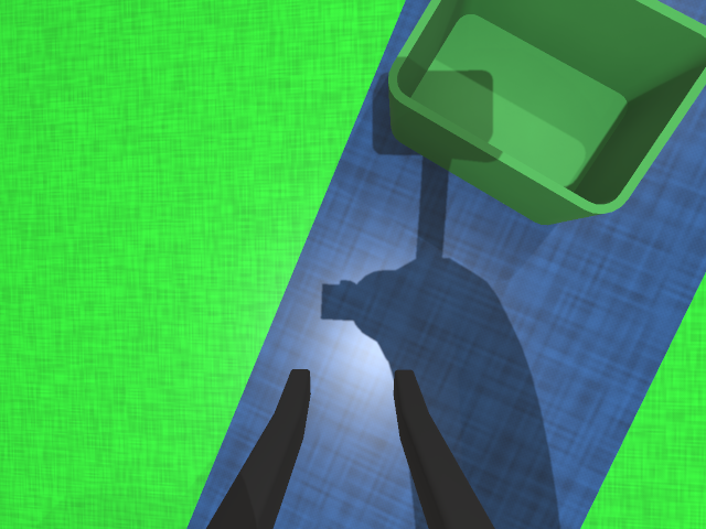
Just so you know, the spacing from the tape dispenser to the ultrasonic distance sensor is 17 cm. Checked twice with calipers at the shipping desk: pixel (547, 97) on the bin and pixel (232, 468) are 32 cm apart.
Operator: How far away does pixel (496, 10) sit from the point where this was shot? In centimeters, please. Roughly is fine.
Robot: 23 cm
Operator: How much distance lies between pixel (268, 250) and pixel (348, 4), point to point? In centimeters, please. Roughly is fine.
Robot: 17 cm
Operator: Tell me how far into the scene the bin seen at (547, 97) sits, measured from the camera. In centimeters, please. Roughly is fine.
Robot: 24 cm
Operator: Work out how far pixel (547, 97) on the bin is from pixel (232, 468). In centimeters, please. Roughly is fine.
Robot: 32 cm
